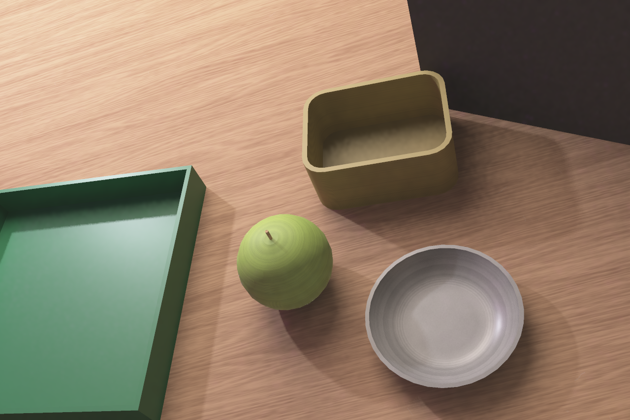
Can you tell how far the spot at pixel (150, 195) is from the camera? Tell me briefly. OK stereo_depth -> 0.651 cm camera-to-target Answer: That 0.651 cm doesn't fit this picture. I'd estimate 0.651m.
